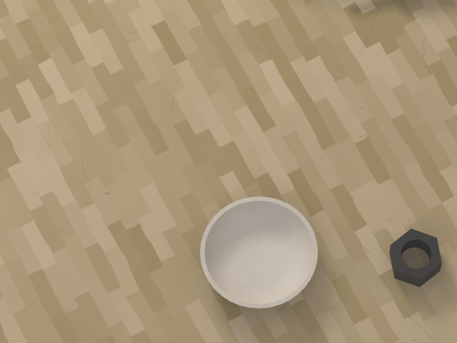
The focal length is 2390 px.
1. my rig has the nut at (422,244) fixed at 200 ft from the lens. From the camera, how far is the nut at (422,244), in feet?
That 200 ft doesn't fit this picture. I'd estimate 5.4 ft.
